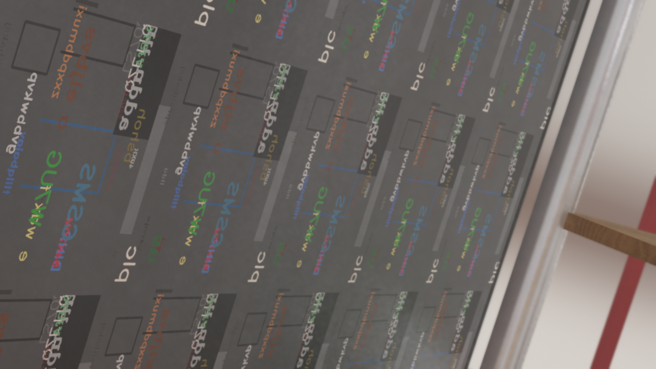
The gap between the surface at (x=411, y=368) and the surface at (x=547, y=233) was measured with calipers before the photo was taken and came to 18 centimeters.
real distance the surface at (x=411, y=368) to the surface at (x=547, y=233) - 18 centimeters
